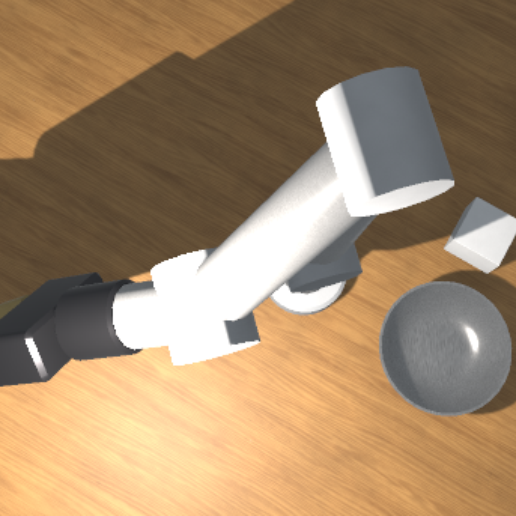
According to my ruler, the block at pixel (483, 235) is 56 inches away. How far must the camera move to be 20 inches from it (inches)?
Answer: 36 inches
